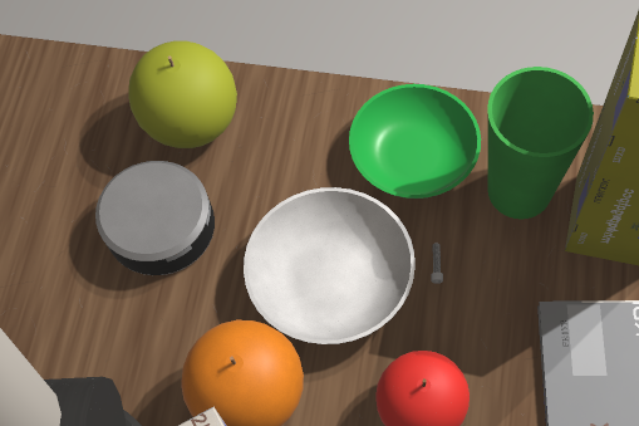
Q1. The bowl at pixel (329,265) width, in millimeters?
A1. 126

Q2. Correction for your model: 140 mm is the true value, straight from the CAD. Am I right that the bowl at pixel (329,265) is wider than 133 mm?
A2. yes

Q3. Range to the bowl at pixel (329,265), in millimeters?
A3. 792

